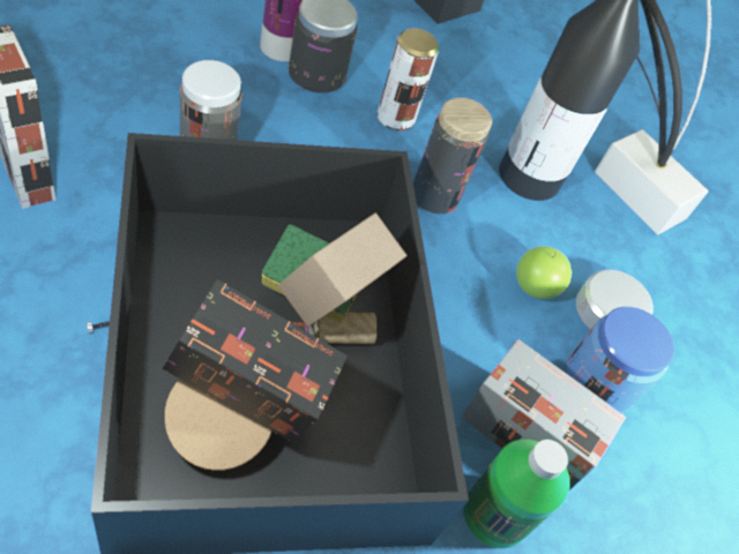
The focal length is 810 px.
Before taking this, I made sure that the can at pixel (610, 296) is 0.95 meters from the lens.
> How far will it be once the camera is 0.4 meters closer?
0.55 meters
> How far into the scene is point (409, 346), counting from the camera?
About 0.84 meters
